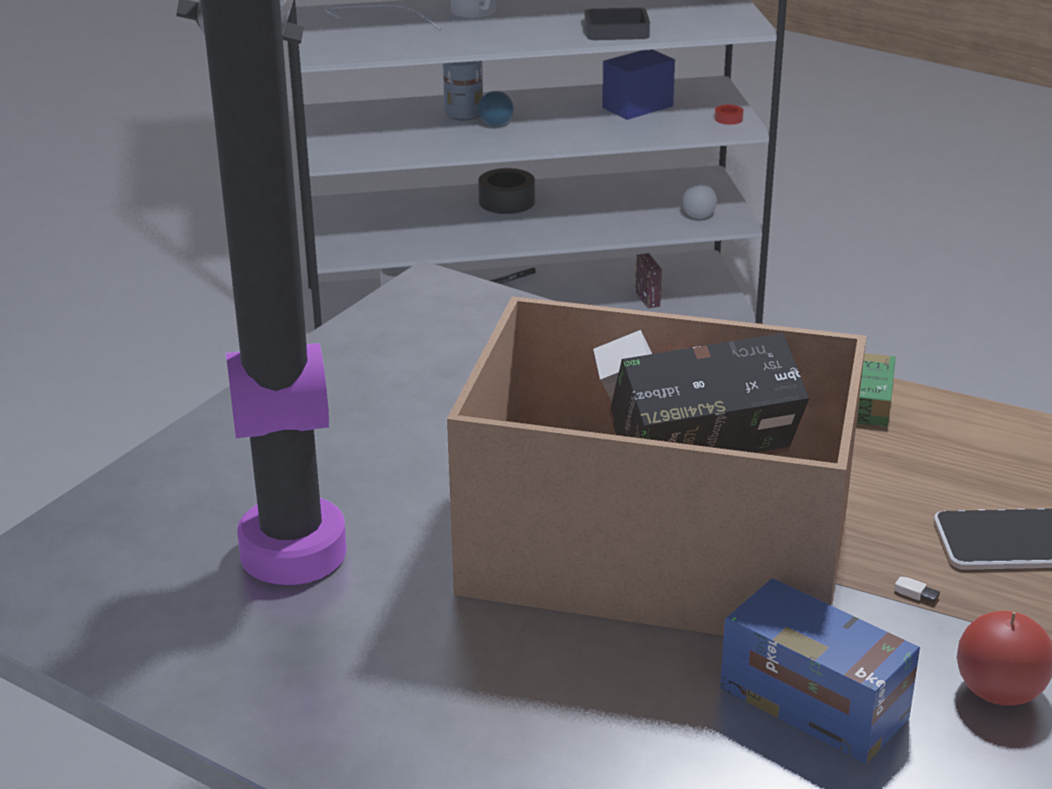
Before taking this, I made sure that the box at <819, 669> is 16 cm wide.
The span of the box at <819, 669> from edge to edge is 16 cm.
